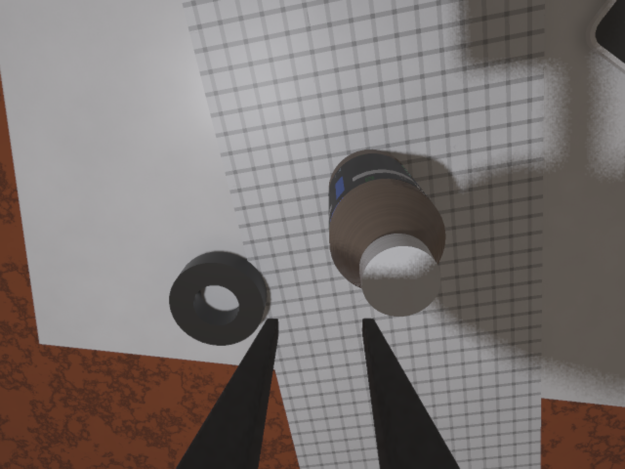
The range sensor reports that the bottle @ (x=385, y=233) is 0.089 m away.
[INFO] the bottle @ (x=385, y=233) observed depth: 0.089 m
